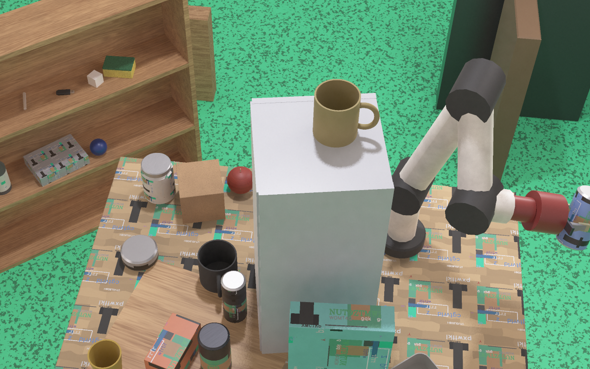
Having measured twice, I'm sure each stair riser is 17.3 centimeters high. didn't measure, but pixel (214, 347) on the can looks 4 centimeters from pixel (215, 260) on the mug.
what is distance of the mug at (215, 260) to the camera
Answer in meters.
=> 2.12 m
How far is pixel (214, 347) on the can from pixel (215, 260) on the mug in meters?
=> 0.32 m
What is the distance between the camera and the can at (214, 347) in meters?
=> 1.85 m
